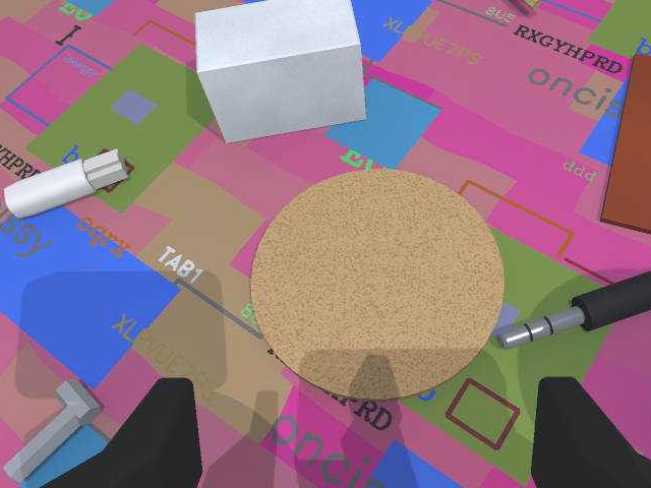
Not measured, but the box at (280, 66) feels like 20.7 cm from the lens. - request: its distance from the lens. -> 22.8 cm
